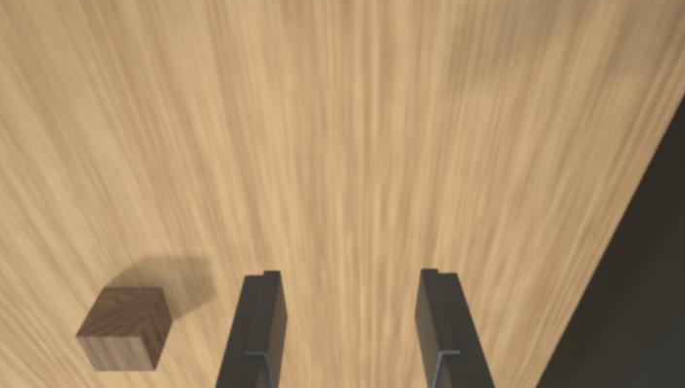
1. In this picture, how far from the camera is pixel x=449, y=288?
Somewhere near 123 millimetres.
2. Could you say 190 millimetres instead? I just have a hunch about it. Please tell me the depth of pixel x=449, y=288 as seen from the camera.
That's 123 millimetres.
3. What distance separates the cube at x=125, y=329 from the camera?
That's 205 millimetres.
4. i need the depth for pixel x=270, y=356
The depth is 110 millimetres.
